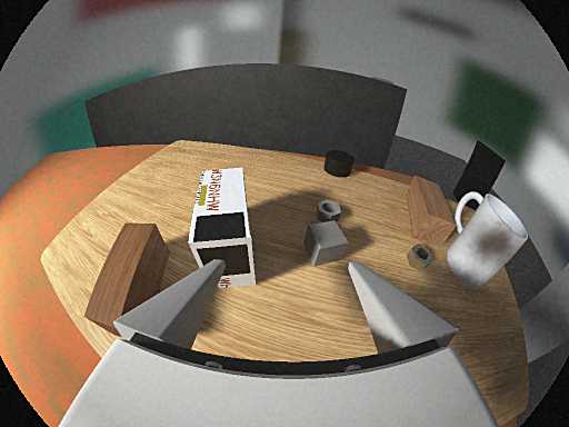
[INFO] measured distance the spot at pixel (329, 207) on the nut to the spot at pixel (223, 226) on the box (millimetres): 145
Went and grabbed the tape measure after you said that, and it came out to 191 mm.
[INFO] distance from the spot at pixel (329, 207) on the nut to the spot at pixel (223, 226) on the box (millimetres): 191
